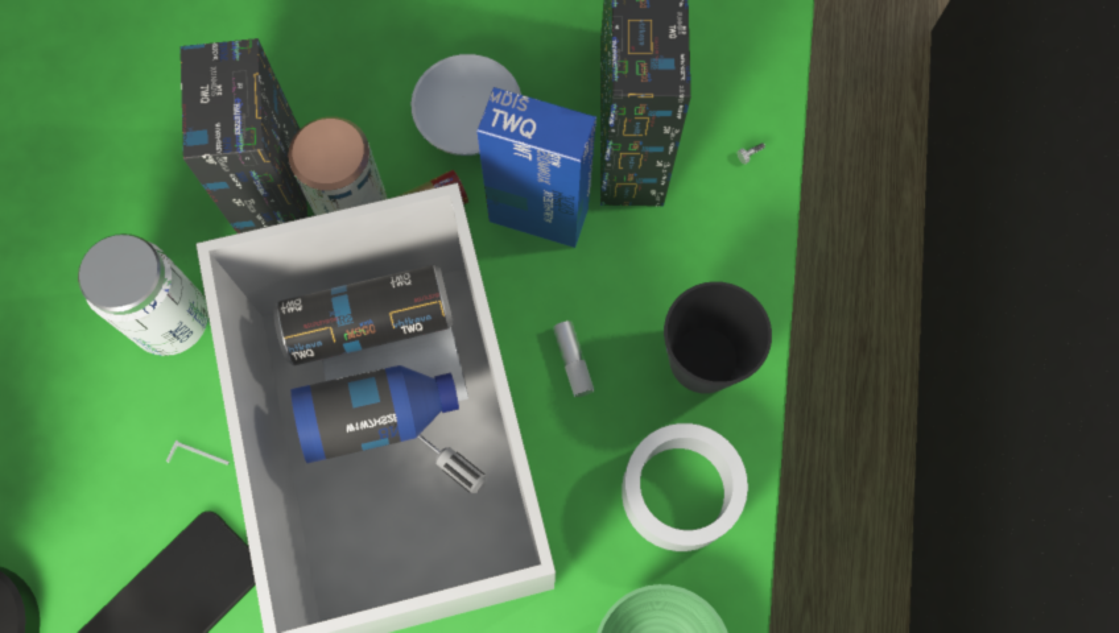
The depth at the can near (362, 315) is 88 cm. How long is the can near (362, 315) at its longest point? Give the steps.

Distance from the camera = 88.0 cm, as given
Endpoints: (277, 335), (446, 295)
Size in the image = sqrt((446 - 277)^2 + (335 - 295)^2) = 174 px
Focal length: about 1130 px
Real size = distance from the camera * size in the image / focal length = 88.0 * 174 / 1130 = 13.6 cm
